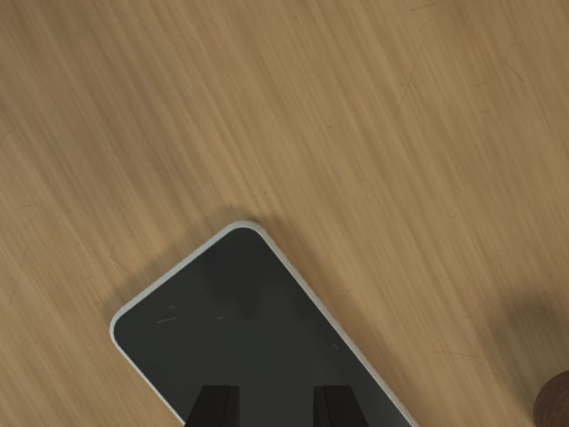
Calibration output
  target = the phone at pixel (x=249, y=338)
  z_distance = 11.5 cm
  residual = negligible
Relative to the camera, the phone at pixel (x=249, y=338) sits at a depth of 11.5 cm.
